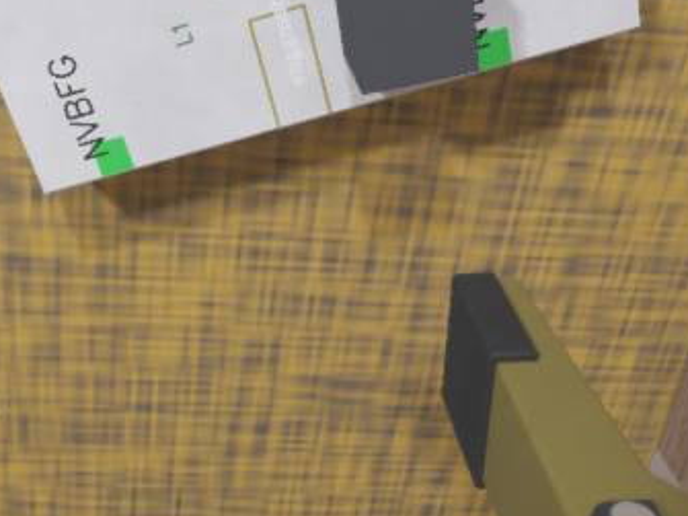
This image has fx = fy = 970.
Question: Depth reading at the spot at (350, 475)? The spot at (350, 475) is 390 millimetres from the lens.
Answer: 390 millimetres

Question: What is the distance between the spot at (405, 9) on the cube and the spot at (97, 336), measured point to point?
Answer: 170 millimetres

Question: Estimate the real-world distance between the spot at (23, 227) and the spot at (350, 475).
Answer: 164 millimetres

